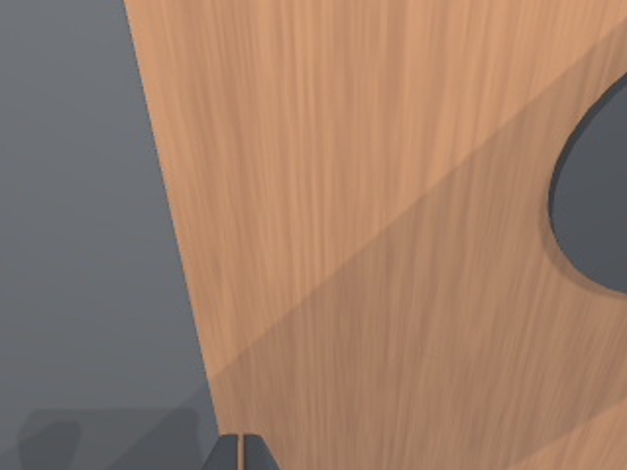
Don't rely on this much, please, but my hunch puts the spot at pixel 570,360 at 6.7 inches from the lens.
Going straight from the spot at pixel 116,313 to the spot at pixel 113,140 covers 2.5 inches.
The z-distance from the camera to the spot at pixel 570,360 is 8.5 inches.
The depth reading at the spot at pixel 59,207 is 6.6 inches.
